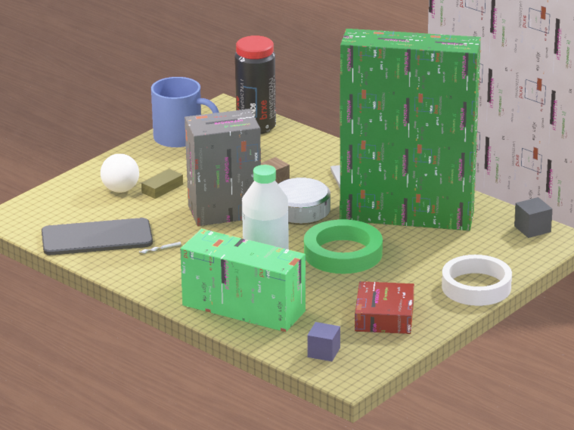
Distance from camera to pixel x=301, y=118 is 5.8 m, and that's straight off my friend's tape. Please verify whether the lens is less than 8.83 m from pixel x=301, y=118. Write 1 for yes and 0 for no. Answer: 1
